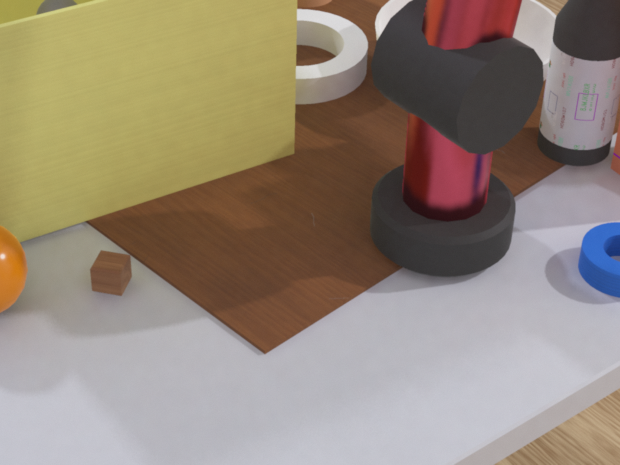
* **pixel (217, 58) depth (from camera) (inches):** 38.3
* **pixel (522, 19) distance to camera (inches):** 45.7
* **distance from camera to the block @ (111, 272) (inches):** 36.1
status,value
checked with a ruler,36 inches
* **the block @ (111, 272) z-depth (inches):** 36
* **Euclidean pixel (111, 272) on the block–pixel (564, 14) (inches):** 14.8
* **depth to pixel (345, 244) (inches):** 38.3
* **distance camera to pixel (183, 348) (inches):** 34.9
